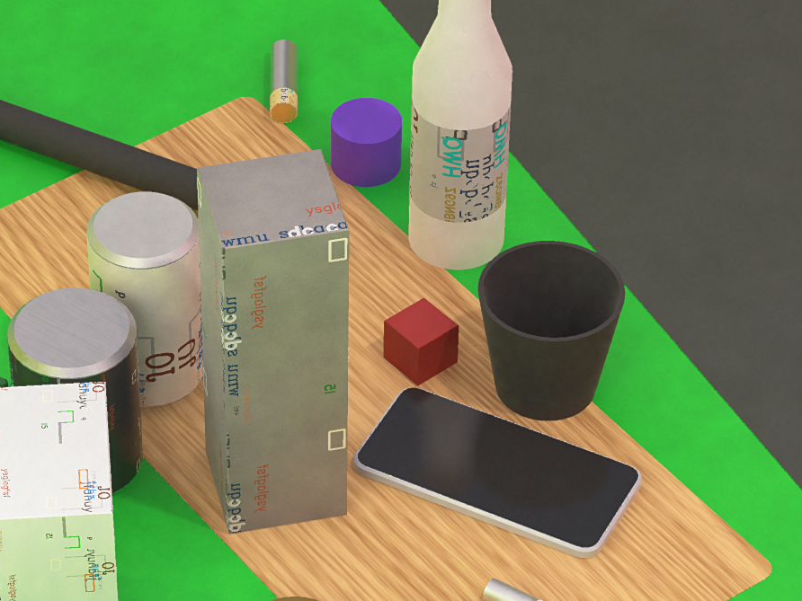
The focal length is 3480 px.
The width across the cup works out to 0.08 m.
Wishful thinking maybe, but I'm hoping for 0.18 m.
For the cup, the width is 0.08 m.
